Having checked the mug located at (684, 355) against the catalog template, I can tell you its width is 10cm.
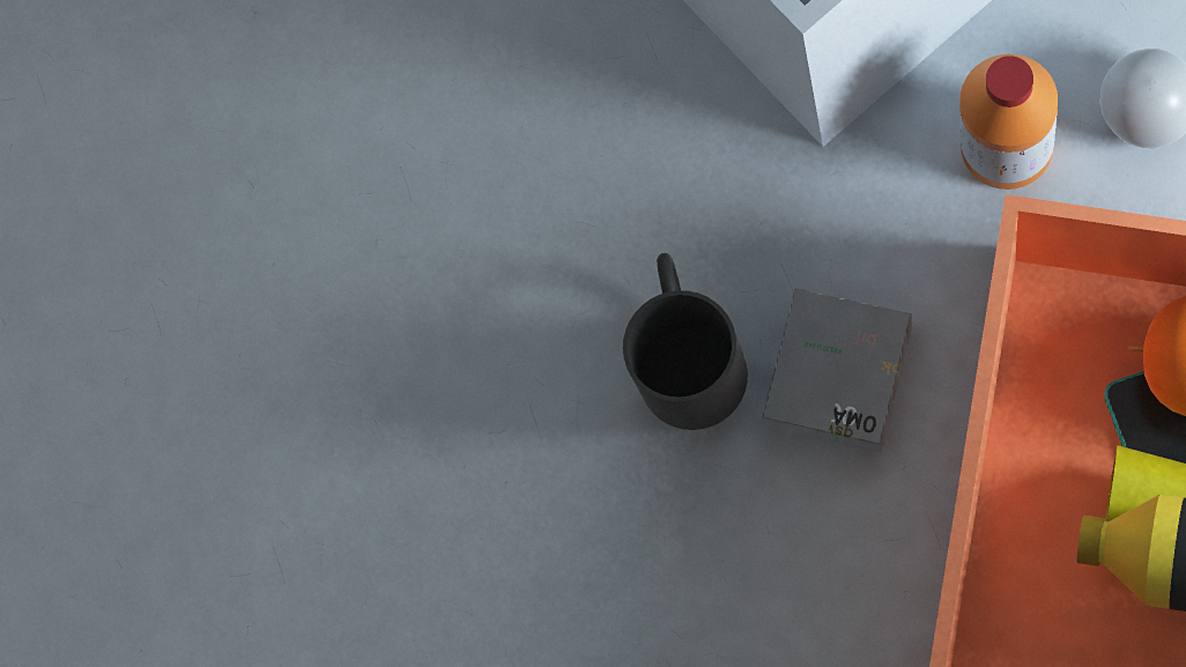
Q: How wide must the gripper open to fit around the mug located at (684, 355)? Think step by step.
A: Actual size ≈ 10.0 cm, as given
Answer: 10.0 cm
